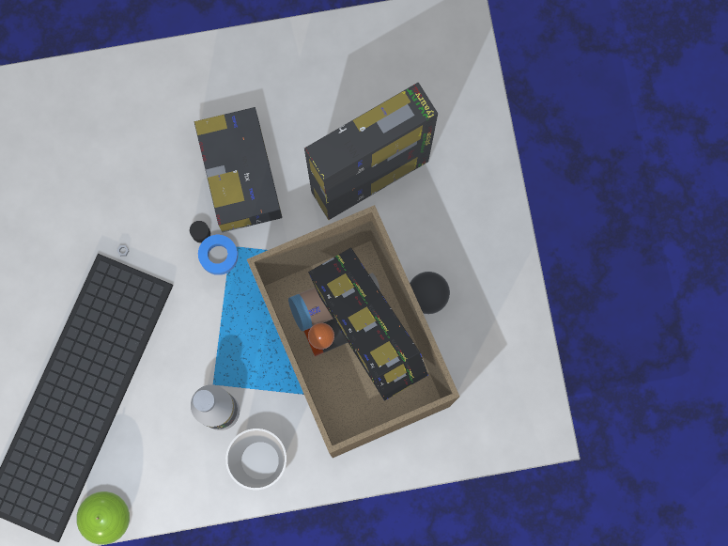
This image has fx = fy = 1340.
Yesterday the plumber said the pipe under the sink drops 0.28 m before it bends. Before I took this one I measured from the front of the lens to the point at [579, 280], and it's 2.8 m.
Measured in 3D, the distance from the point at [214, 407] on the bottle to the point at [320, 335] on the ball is 0.21 m.
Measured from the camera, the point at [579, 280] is 2.8 m away.
